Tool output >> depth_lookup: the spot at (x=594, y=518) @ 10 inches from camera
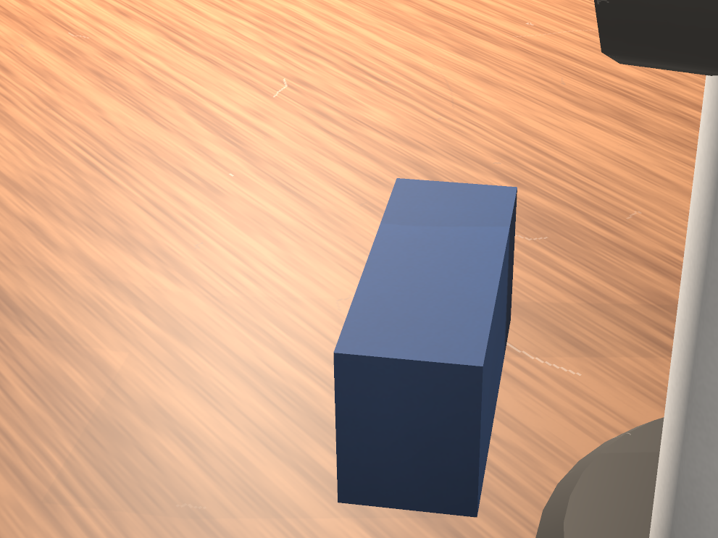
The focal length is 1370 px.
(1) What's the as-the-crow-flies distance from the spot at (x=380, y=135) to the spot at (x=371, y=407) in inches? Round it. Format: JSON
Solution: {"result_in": 8}
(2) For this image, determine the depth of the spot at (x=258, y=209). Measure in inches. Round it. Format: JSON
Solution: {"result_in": 18}
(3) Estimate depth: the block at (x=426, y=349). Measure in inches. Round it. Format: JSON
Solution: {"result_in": 12}
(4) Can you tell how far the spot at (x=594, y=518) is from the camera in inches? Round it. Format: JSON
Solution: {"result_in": 10}
